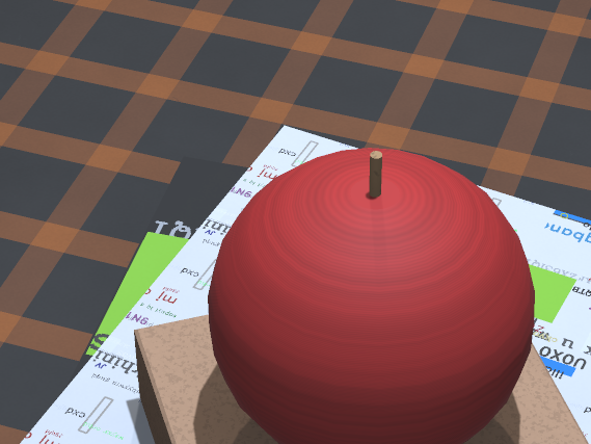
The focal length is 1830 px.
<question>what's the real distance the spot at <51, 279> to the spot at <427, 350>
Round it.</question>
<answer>18 centimetres</answer>
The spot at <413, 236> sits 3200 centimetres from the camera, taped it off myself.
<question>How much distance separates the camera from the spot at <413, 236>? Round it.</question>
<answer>It looks closer to 37 centimetres, so I'd double-check that 3200 centimetres.</answer>
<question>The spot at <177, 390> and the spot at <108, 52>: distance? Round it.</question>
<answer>21 centimetres</answer>
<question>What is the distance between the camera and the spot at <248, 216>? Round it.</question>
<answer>39 centimetres</answer>
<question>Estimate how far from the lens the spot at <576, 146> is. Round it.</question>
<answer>57 centimetres</answer>
